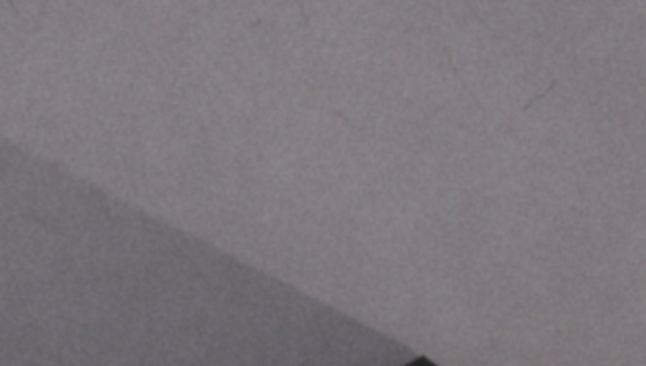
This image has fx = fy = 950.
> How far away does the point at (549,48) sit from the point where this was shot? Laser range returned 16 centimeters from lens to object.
16 centimeters
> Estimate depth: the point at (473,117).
15.8 centimeters
